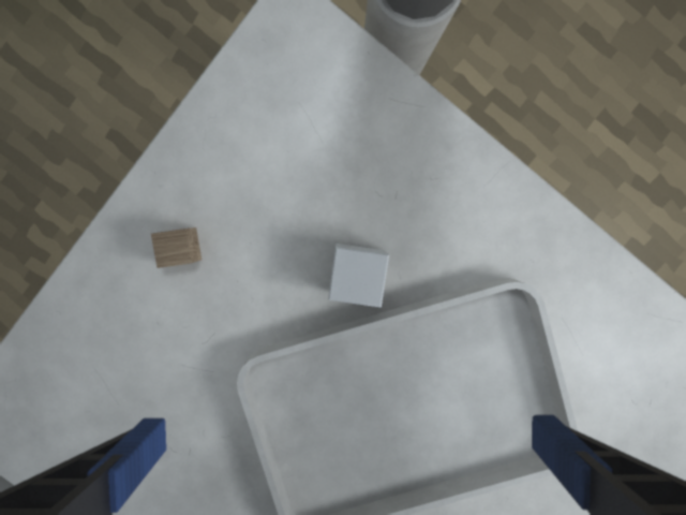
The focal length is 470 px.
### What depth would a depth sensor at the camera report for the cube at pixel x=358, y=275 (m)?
0.434 m.

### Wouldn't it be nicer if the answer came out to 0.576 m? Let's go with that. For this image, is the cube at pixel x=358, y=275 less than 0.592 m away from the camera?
Yes.

